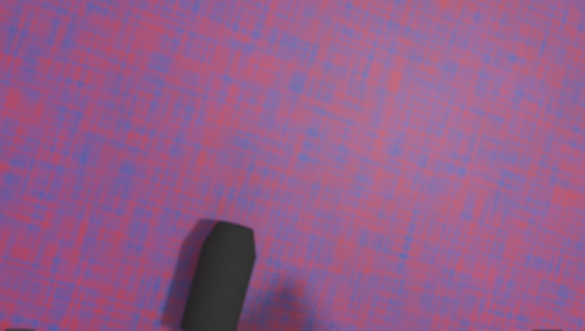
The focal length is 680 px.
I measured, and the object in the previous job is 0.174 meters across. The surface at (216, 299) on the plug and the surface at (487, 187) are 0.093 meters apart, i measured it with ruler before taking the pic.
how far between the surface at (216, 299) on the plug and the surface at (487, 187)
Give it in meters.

0.093 meters

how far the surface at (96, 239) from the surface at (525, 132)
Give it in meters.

~0.135 meters

